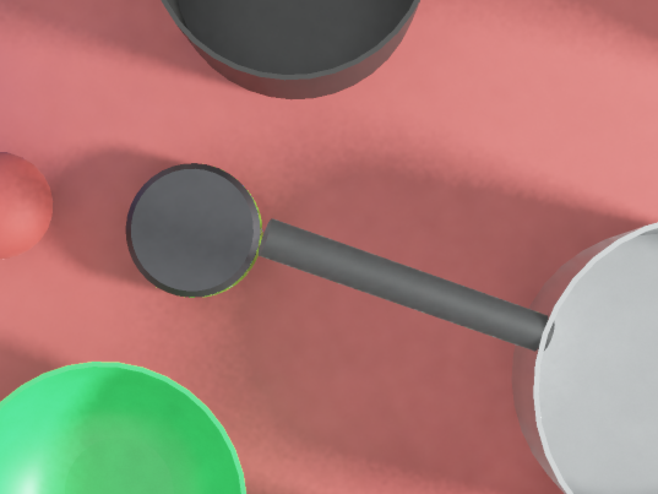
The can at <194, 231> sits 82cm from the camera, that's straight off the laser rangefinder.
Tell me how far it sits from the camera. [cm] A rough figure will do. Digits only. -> 82
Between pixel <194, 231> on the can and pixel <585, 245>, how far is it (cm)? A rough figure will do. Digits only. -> 25
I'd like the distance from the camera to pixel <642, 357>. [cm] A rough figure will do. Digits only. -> 85
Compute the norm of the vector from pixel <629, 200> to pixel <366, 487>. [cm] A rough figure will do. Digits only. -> 25
